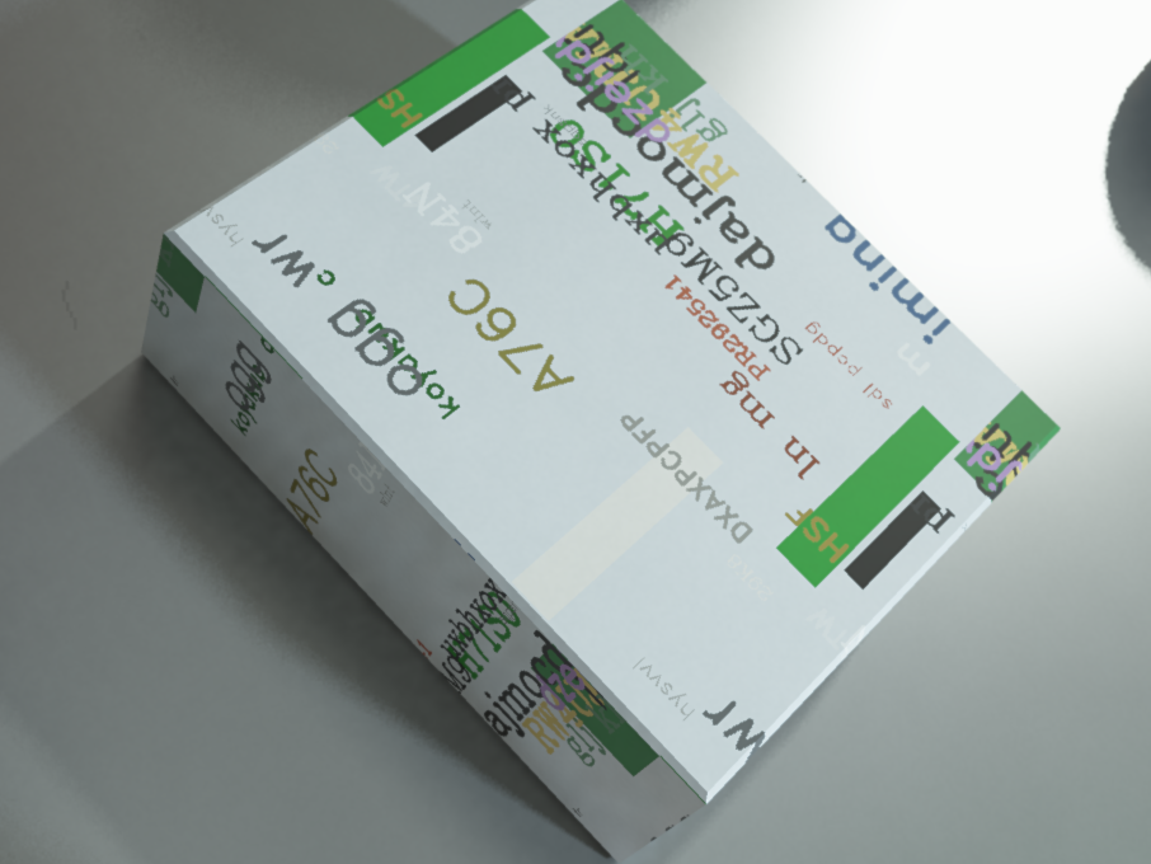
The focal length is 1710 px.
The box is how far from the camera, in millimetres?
The box sits 199 millimetres from the camera.
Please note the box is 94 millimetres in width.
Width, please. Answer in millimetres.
The width of the box is 94 millimetres.
